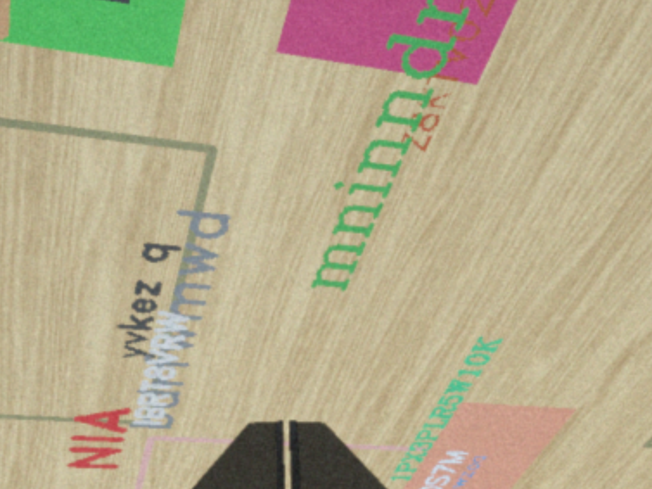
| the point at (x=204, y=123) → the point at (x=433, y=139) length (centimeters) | 8 |
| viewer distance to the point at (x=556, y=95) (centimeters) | 26.6 |
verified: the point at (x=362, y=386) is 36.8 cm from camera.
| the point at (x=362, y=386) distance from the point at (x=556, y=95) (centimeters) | 16.7 |
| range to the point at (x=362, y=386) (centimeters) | 36.8 |
